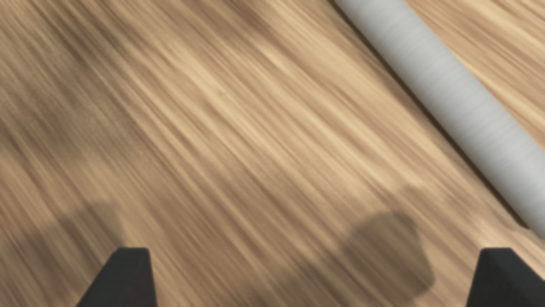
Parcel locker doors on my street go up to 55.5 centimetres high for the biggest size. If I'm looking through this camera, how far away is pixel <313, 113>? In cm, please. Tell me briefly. I'd estimate 11.9 centimetres.
